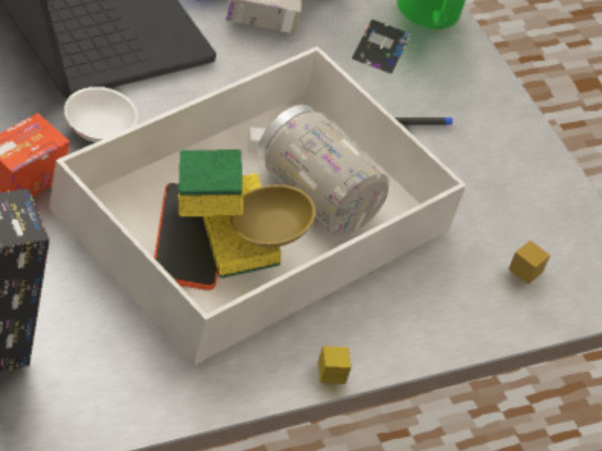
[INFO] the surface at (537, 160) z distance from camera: 2.4 m.
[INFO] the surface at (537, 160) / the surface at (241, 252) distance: 0.44 m.
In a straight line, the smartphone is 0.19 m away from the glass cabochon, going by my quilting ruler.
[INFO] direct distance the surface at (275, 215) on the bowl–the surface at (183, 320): 0.18 m.
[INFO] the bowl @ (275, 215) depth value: 2.17 m.
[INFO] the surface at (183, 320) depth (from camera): 2.06 m.
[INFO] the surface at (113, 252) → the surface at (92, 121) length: 0.23 m.
